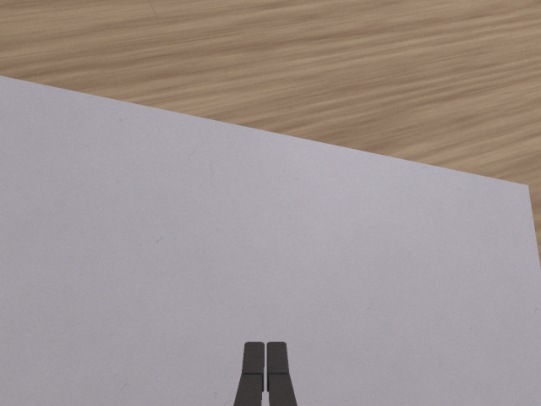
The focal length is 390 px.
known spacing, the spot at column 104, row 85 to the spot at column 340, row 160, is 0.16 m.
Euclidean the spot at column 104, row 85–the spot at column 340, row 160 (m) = 0.16
